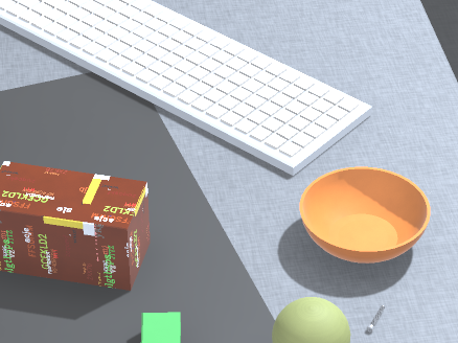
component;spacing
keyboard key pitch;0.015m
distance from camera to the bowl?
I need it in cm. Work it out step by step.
Physical size: about 11.9 cm
Endpoints: (301, 215), (429, 215)
Size in the image = 429 - 301 = 128 px
Focal length: about 1620 px
Depth = focal length * physical size / size in the image = 1620 * 11.9 / 128 = 150.6 cm
